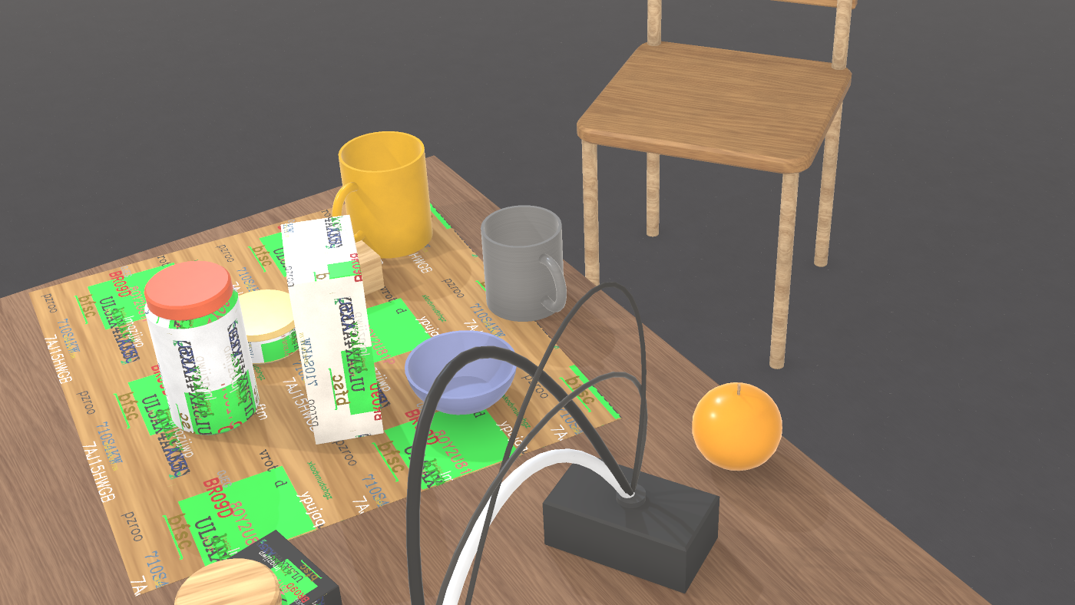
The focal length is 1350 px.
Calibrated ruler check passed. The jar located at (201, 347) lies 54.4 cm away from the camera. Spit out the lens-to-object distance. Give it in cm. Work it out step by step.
Distance ~ 54.4 cm (given)
So the depth is 54.4 cm.
